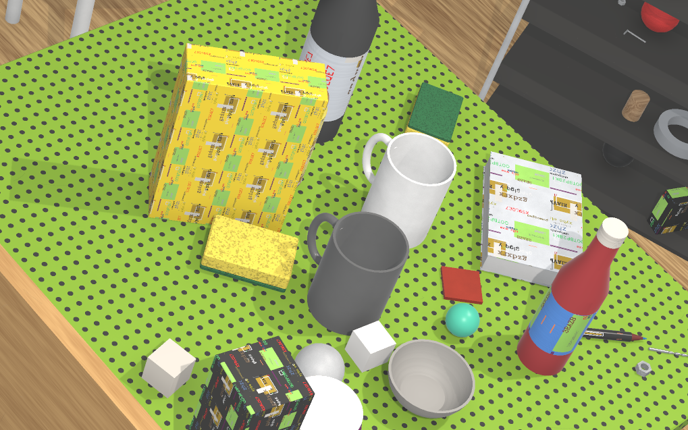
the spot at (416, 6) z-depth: 3.71 m
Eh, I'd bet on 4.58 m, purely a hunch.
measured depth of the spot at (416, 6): 3.71 m
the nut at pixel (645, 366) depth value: 2.04 m
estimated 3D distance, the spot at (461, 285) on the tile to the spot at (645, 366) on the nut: 0.24 m
